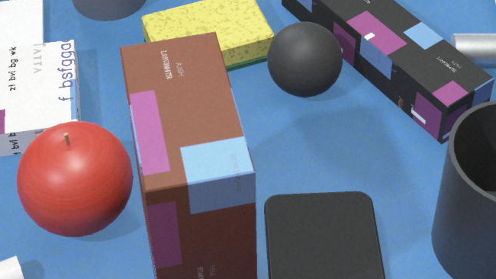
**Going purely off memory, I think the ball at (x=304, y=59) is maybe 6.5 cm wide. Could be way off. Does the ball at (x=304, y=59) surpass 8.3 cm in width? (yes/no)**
No

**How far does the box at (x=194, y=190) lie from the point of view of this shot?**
About 48.6 cm.

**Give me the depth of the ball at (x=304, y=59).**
Approximately 70.8 cm.

